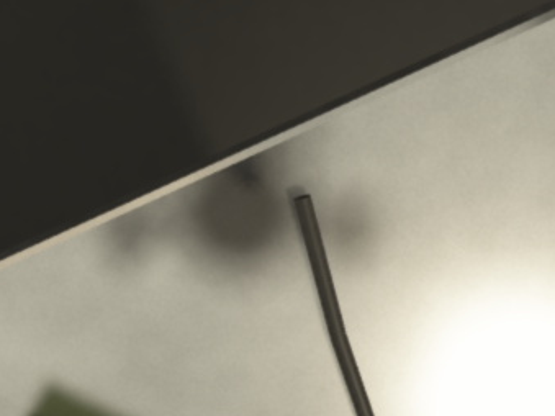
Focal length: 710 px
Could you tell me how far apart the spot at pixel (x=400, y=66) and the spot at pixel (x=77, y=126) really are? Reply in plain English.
Straight line: 0.485 meters.
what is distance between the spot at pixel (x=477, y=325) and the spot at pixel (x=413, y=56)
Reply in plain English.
Approximately 0.921 meters.
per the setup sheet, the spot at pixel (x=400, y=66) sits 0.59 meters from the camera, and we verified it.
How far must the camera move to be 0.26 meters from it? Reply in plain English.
It works out to 0.33 meters.
